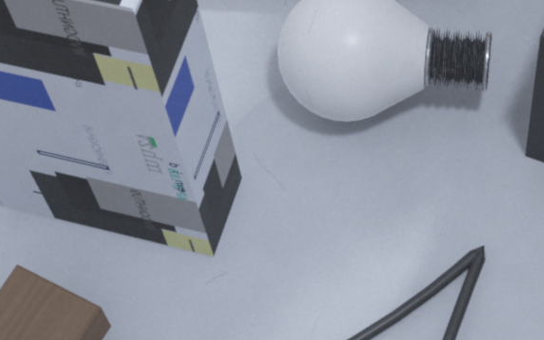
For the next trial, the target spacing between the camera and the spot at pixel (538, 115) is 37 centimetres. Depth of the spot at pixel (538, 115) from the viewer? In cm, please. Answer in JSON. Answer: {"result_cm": 54.6}
